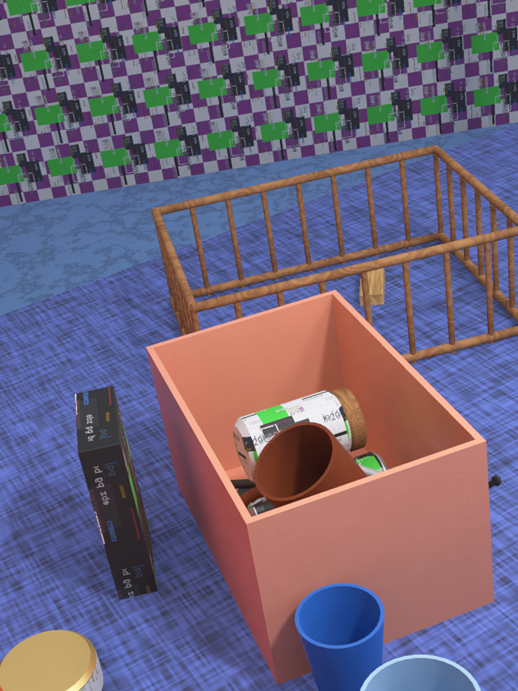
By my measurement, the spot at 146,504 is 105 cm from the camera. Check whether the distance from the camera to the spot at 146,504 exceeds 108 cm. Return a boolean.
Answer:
false
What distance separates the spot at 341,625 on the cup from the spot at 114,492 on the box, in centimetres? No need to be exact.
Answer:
21
